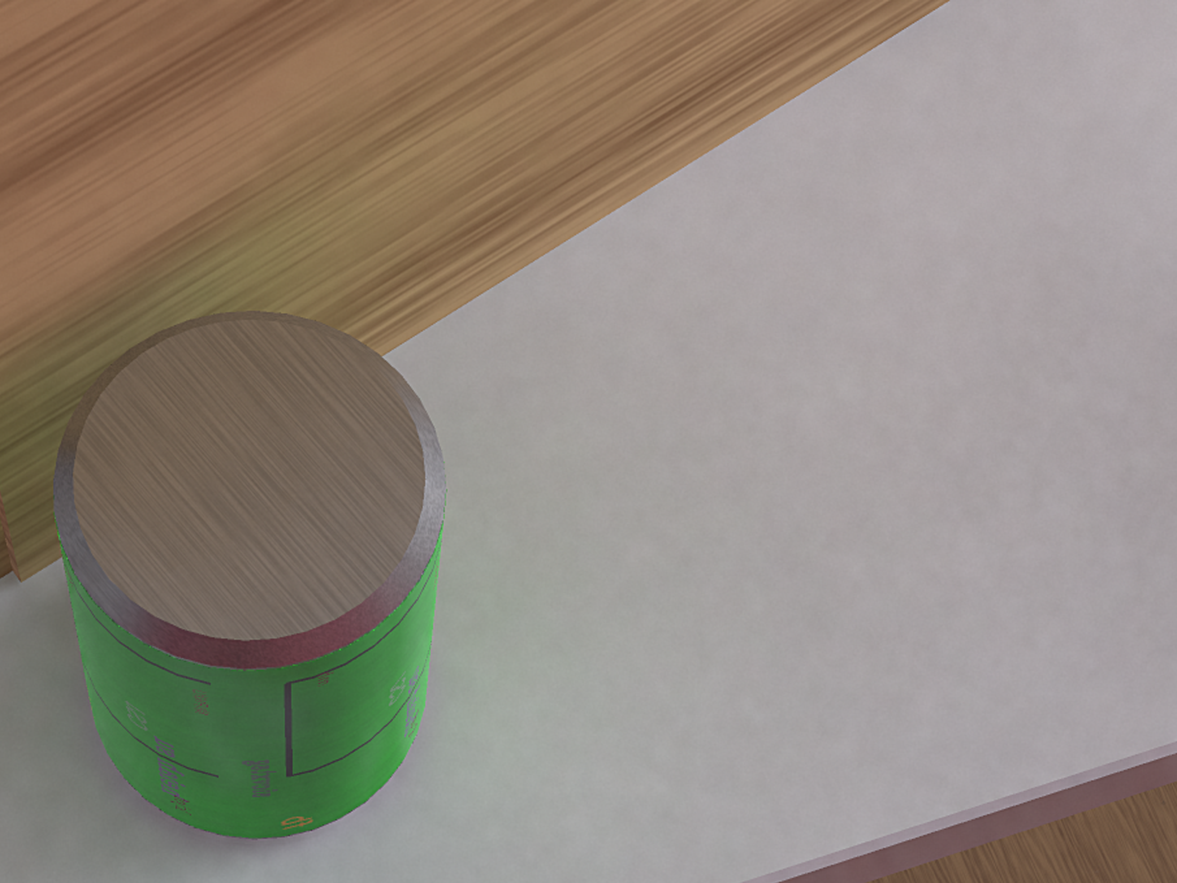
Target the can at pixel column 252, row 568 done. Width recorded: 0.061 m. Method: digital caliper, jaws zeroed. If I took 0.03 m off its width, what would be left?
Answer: 0.031 m.
